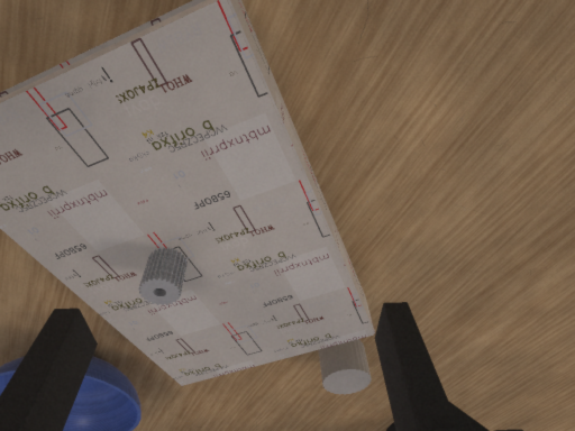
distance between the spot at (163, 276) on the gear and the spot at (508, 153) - 209 mm
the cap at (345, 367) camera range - 318 mm
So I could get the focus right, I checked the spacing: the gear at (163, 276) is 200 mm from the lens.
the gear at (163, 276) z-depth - 200 mm
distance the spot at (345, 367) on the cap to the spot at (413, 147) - 186 mm
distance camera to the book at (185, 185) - 191 mm
